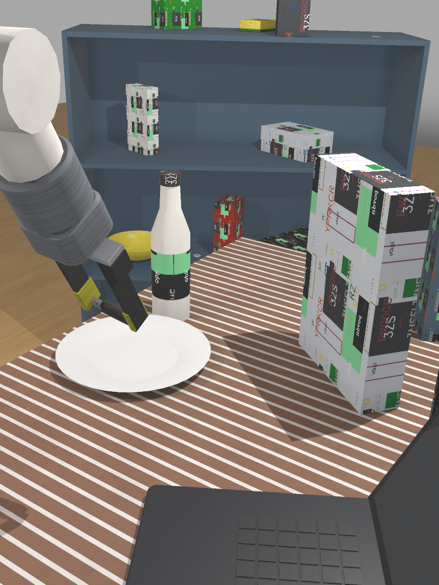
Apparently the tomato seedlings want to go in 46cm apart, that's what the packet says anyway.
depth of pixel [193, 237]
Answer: 211.6cm.
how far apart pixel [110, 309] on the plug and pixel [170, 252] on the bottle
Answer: 35.5cm.
